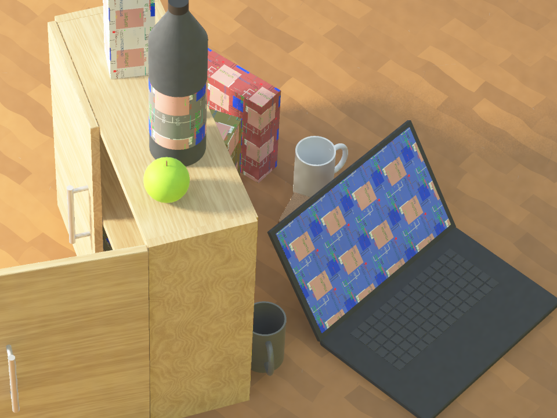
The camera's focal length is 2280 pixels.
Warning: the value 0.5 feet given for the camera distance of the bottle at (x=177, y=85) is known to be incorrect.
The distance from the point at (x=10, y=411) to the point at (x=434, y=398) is 2.3 feet.
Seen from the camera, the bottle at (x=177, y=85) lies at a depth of 11 feet.
